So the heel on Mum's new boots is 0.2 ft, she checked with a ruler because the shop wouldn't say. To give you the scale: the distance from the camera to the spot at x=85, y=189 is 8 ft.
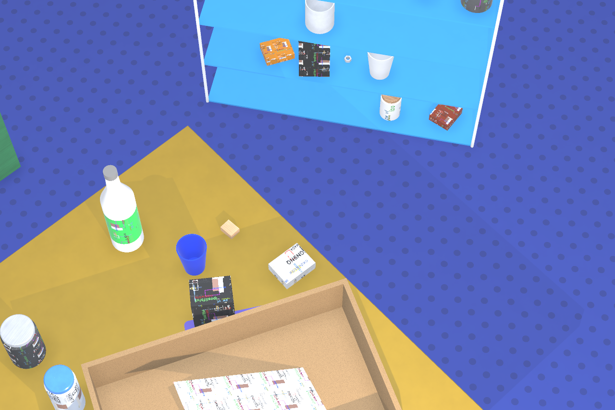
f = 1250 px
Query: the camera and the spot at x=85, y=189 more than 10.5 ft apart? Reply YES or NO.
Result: NO
